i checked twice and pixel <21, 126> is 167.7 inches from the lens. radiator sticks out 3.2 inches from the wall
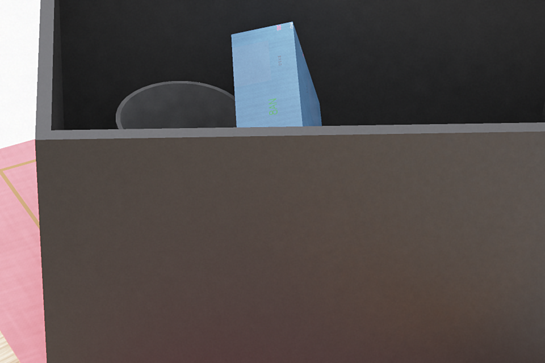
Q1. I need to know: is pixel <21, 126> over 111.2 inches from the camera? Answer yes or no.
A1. Yes

